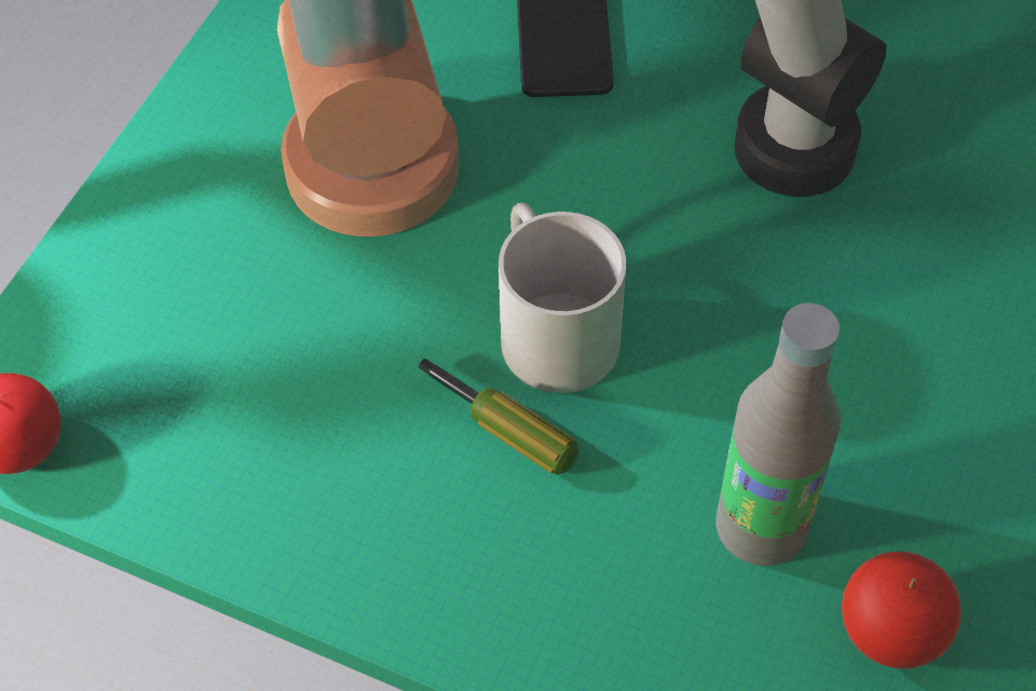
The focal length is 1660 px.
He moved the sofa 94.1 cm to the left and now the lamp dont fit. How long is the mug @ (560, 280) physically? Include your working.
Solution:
Depth ~ 111.8 cm
Edges: (552, 392), (566, 212)
Size in the image = sqrt((566 - 552)**2 + (392 - 212)**2) = 181 px
Actual size = depth * size in the image / focal length = 111.8 * 181 / 1660 = 12.2 cm
